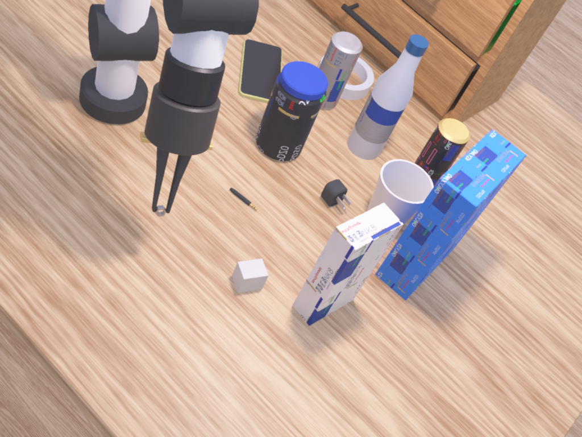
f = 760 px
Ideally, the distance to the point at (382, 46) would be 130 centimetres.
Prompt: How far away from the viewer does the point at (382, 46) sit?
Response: 140.6 centimetres

